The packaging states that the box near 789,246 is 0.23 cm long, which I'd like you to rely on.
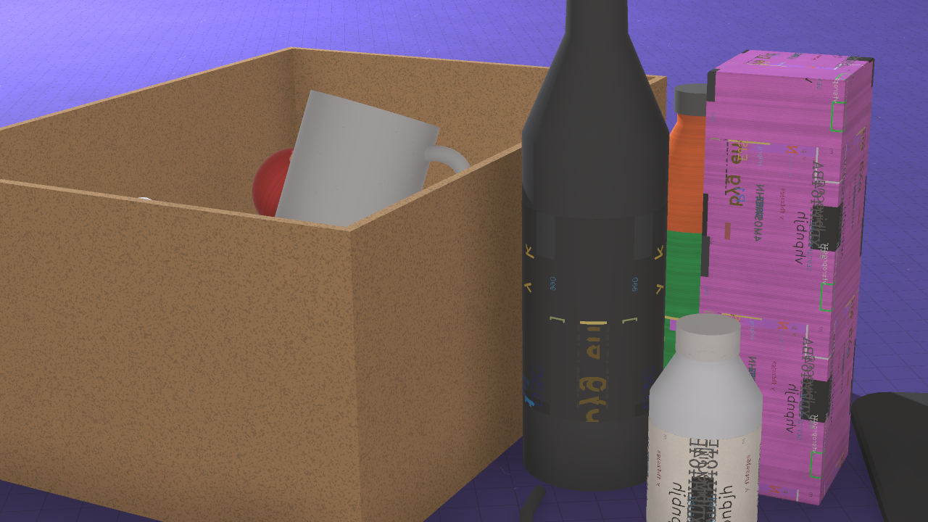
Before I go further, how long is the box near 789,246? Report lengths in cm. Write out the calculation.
0.23 cm can't be right, so I'll go by the picture.
Distance from the camera ≈ 78.6 cm
Edge pixels: (762, 494), (792, 52)
Apparent size = √((792 - 762)² + (494 - 52)²) = 443 px
Focal length ≈ 1520 px
True size = distance from the camera × apparent size / focal length = 78.6 × 443 / 1520 = 22.9 cm
